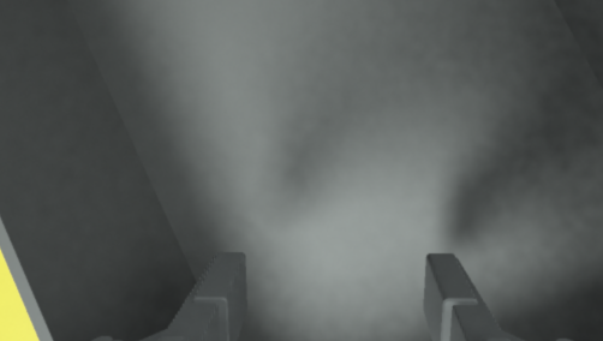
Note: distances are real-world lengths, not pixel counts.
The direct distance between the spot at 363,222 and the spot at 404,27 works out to 7.4 cm.
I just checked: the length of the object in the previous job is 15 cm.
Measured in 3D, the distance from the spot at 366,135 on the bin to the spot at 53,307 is 11.4 cm.
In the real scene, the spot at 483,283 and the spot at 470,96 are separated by 6.7 cm, point to point.
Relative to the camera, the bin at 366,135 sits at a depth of 19.7 cm.
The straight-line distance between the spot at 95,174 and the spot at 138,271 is 3.8 cm.
